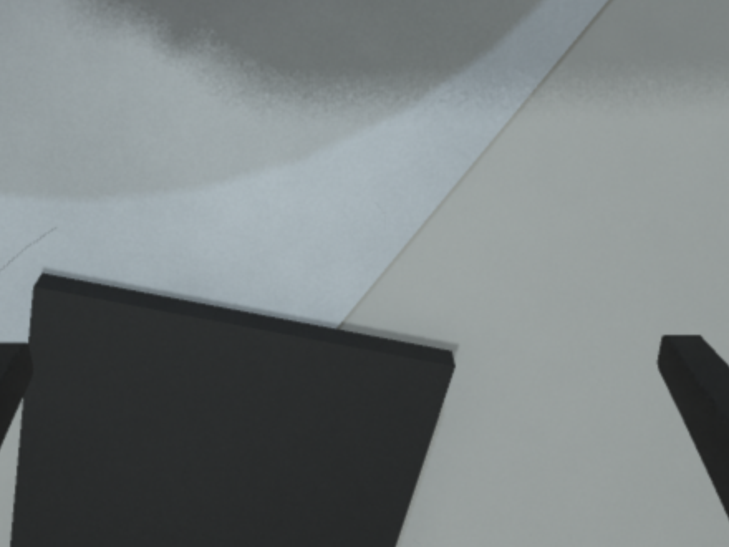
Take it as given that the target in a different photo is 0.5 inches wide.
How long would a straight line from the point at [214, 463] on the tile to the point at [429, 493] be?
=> 2.1 inches
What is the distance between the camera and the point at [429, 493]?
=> 8.8 inches
